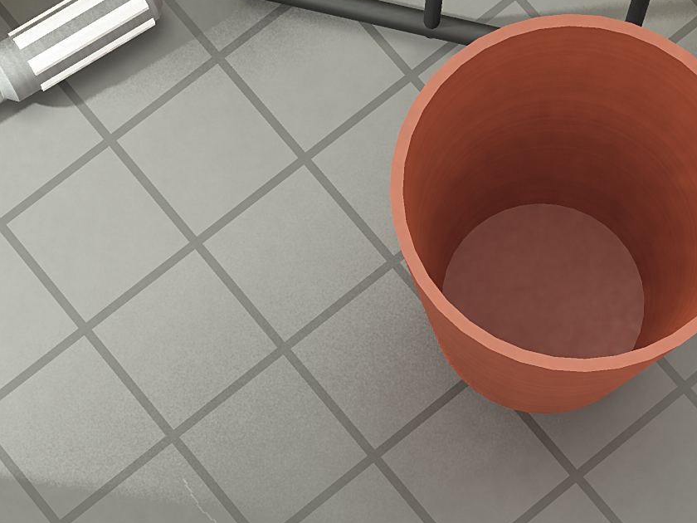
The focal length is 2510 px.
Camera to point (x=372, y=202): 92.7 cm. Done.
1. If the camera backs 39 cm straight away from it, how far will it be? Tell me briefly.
It works out to 131.7 cm.
